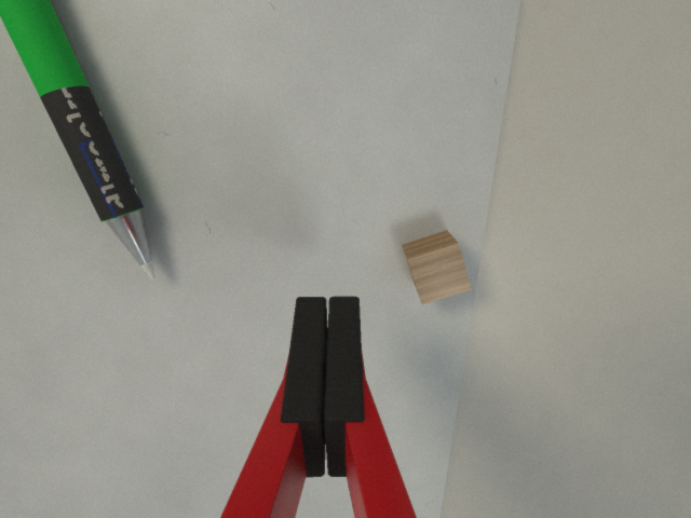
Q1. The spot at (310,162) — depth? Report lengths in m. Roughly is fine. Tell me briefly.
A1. It's 0.16 m away.

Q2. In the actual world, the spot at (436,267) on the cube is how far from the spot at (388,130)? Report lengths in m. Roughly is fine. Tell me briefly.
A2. That's roughly 0.05 m.

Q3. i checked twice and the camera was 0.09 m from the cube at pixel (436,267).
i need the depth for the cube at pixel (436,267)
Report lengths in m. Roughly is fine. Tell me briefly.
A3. 0.09 m from the camera.

